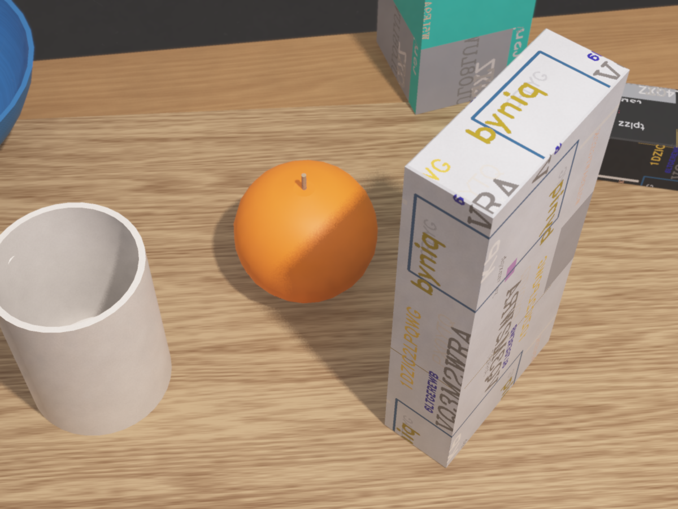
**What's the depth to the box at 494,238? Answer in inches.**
15 inches

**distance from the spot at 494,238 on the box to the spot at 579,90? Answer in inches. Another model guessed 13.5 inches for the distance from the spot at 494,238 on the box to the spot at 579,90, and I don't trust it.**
2.8 inches

